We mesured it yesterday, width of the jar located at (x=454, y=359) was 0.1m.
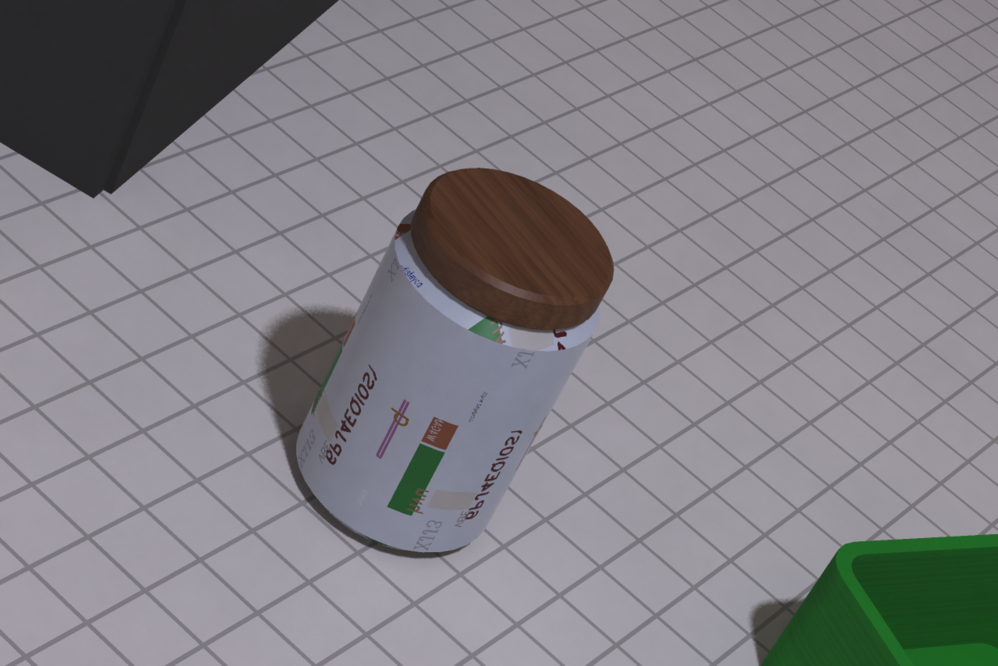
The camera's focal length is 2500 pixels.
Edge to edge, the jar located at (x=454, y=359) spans 0.1m.
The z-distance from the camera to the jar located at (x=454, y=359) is 1.11m.
